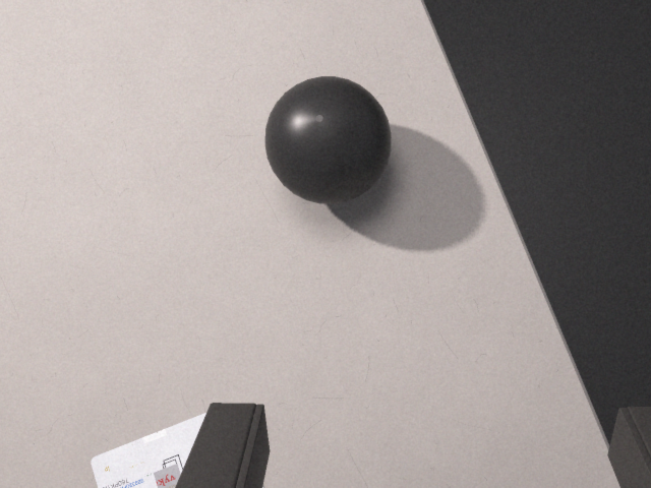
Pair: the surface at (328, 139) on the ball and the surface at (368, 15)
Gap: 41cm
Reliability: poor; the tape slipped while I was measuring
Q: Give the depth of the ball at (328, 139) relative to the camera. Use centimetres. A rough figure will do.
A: Looks like 30cm.
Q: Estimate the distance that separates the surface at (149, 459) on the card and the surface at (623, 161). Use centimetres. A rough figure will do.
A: roughly 94cm
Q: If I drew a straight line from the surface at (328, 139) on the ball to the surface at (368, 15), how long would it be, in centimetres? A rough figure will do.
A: That's roughly 12cm.
